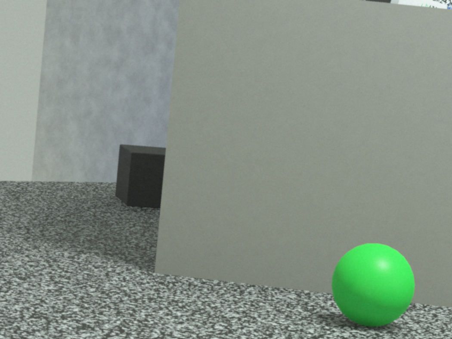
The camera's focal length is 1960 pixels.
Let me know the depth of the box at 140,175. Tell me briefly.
The depth is 6.2 feet.
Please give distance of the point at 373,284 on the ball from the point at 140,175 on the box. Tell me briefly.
approx 2 feet
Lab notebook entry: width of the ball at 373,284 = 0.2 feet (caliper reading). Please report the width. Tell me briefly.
According to the information above, 0.2 feet.
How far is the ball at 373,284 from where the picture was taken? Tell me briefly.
It's 4.7 feet away.
